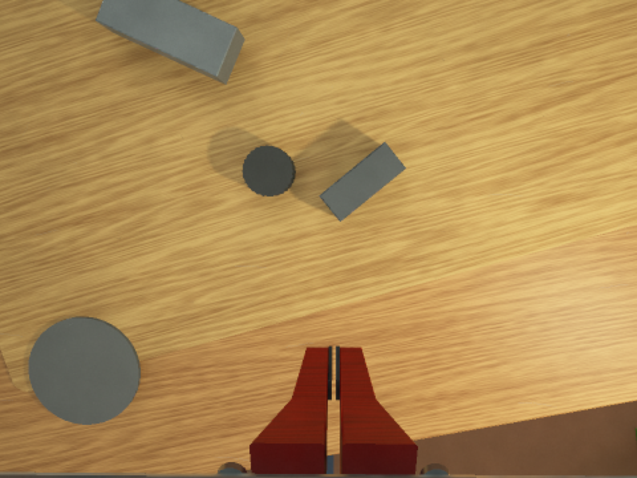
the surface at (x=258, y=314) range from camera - 41 cm.
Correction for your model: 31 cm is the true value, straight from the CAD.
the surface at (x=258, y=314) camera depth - 31 cm.
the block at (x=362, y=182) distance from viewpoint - 27 cm.
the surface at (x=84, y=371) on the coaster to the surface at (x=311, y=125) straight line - 22 cm.
